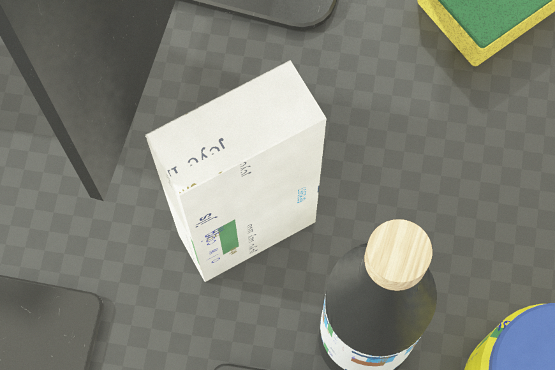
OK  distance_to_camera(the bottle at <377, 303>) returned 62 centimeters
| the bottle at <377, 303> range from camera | 62 centimeters |
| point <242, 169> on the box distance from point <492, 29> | 31 centimeters |
